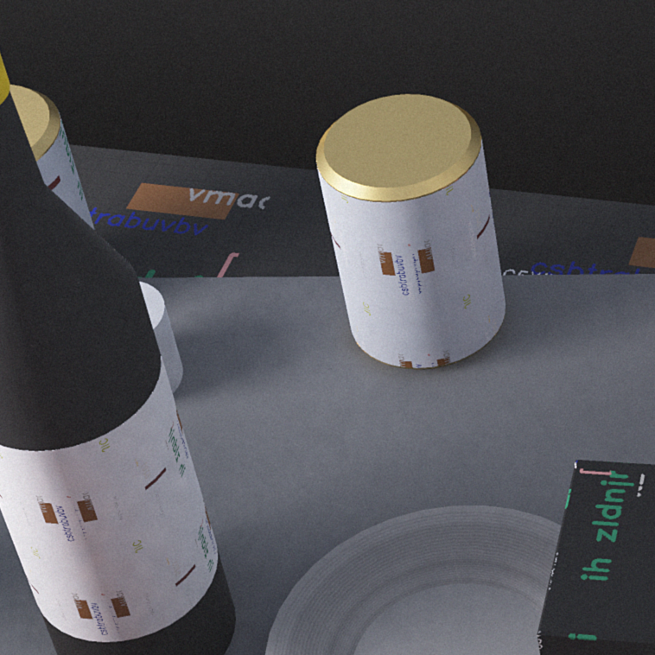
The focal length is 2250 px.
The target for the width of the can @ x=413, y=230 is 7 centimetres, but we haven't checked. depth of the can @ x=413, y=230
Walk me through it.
True size ≈ 7.2 cm
Edge pixels: (334, 247), (492, 216)
Size in the image = √((492 - 334)² + (247 - 216)²) = 161 px
Distance from the camera = focal length · true size / size in the image = 2250 · 7.2 / 161 = 100.6 cm
